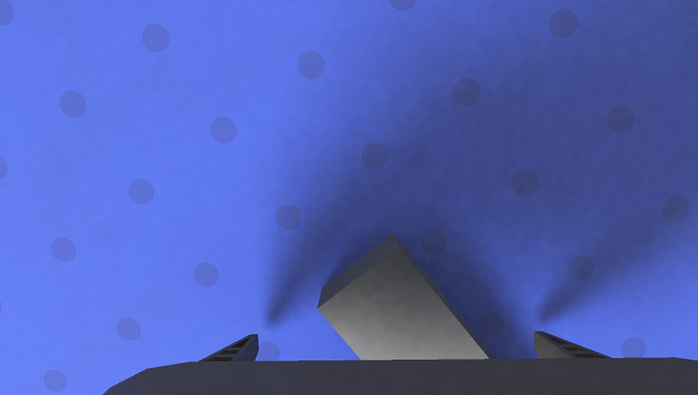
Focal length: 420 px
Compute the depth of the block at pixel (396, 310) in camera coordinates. 122 millimetres
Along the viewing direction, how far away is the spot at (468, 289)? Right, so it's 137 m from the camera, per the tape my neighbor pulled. About 137 millimetres, going by the photo. Is 137 m a typo?
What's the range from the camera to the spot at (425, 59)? 127 millimetres
